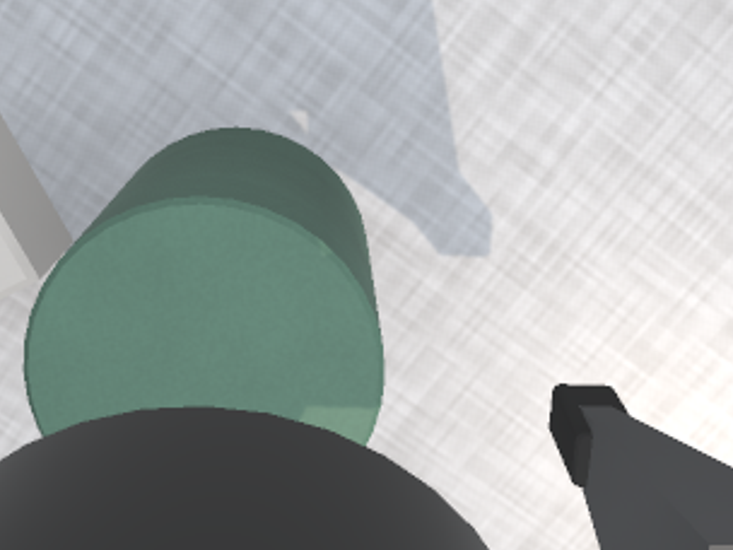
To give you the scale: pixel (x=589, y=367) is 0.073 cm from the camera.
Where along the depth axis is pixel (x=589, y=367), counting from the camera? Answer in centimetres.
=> Roughly 22.5 cm. The 0.073 cm figure must have the wrong number or unit.
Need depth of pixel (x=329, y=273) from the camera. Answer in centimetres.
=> 15 cm
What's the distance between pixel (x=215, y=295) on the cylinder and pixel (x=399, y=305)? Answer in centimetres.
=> 7.5 cm
